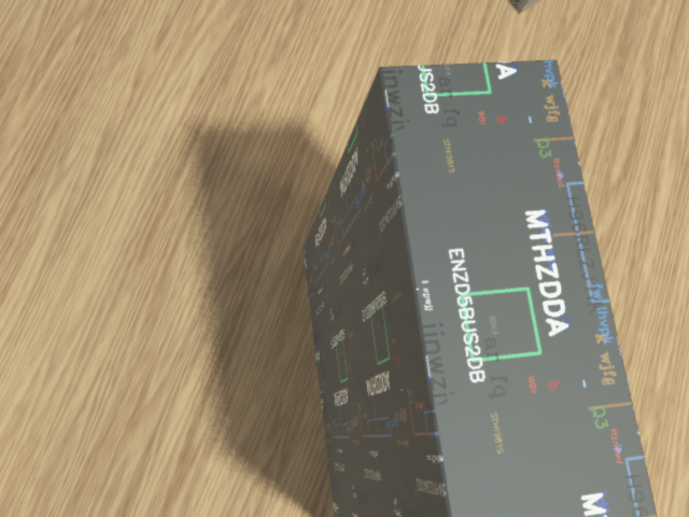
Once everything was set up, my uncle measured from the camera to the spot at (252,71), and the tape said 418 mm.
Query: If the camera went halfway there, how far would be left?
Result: 209 mm
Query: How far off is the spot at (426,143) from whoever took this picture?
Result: 200 mm
